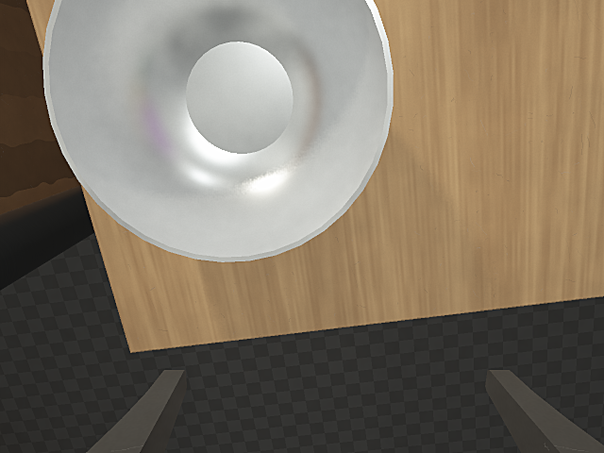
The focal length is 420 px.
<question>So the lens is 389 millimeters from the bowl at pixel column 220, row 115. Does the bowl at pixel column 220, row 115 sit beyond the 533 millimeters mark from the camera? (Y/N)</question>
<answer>N</answer>
